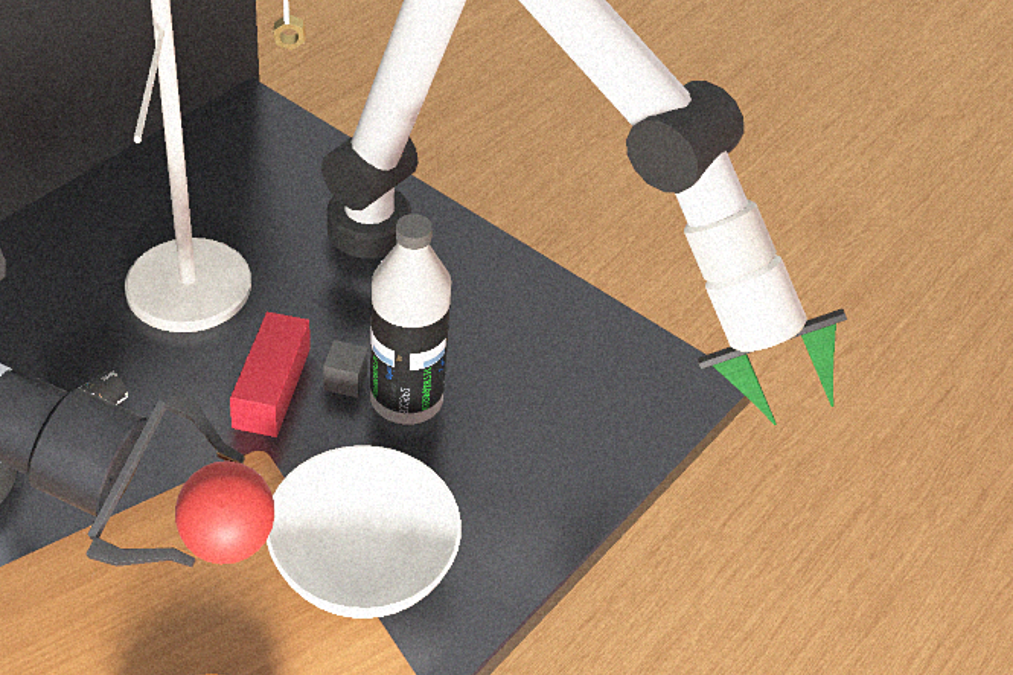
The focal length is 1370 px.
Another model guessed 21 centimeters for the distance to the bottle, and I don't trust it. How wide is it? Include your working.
Depth: about 117.7 cm
Edge pixels: (372, 318), (449, 320)
Span in the image = sqrt((449 - 372)^2 + (320 - 318)^2) = 77 px
True span = depth * span in the image / focal length = 117.7 * 77 / 1370 = 6.6 cm
